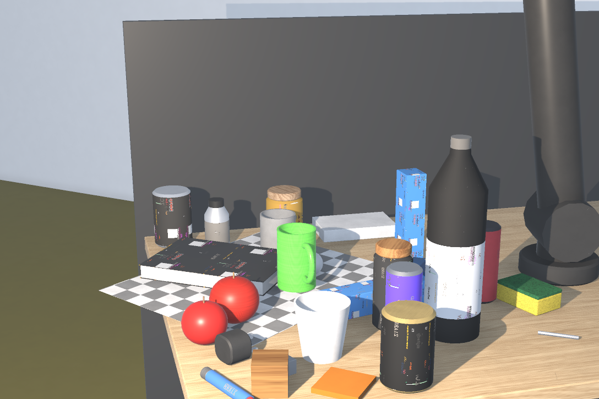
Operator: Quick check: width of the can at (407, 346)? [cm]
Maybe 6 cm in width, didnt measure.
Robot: Approximately 7 cm.
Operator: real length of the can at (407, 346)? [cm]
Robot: Around 13 cm, longest side.
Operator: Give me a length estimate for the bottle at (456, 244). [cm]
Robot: Approximately 32 cm.
